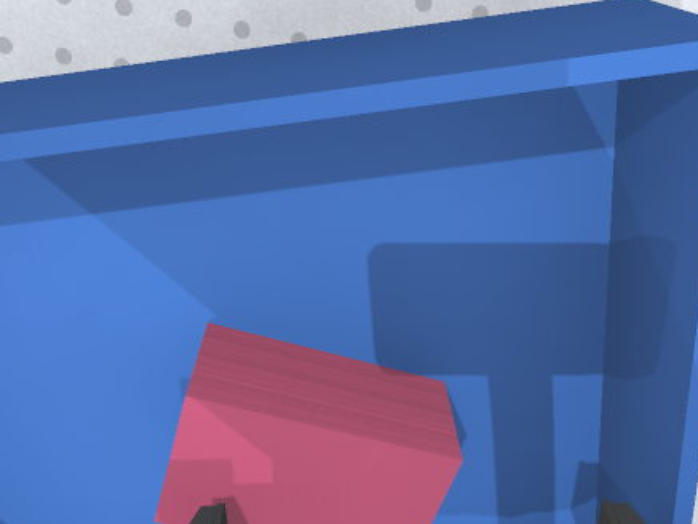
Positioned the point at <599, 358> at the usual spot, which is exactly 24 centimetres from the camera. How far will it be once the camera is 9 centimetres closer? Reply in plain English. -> It works out to 15 centimetres.
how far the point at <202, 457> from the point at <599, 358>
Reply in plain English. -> 13.4 centimetres
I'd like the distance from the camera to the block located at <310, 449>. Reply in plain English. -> The camera is 20.4 centimetres from the block located at <310, 449>.
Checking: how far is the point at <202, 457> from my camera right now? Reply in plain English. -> It's 20.5 centimetres away.
